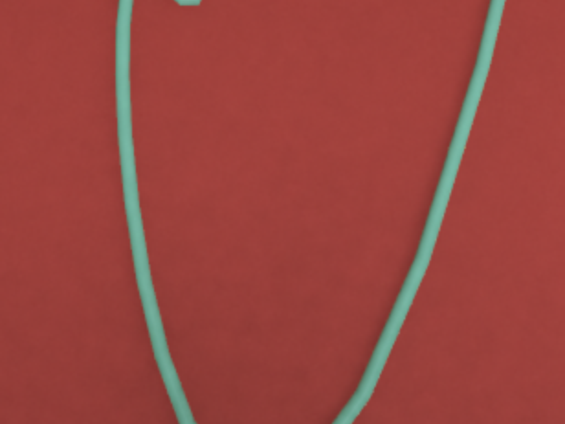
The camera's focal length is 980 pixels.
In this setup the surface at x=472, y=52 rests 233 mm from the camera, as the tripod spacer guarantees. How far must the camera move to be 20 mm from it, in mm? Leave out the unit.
213

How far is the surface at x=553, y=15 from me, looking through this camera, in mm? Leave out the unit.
237

